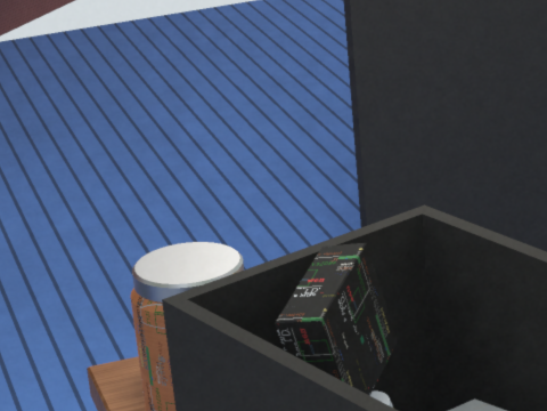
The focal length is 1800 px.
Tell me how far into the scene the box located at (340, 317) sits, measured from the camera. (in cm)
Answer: 102.5 cm
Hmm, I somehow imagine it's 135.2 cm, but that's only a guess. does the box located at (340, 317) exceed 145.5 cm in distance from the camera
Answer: No
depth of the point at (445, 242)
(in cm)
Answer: 113.2 cm
